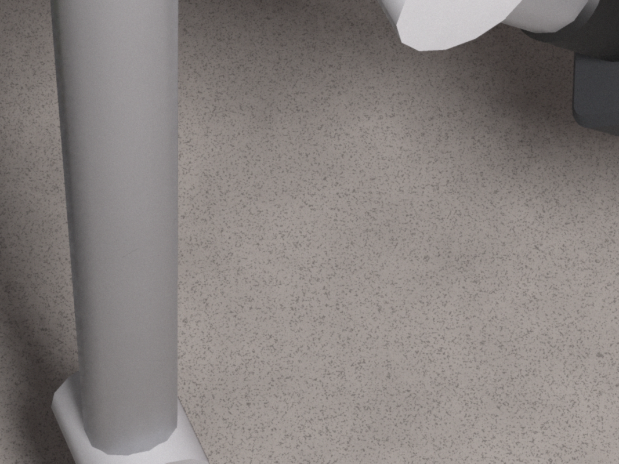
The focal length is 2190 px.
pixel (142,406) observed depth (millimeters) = 910
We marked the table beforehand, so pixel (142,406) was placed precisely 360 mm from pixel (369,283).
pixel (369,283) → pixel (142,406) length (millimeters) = 360
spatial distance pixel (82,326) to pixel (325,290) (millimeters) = 397
